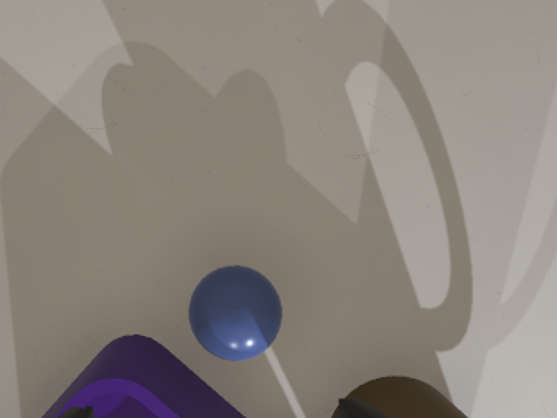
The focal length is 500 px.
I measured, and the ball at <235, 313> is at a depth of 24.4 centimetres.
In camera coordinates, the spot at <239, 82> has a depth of 28.7 centimetres.
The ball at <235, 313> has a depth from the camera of 24.4 centimetres.
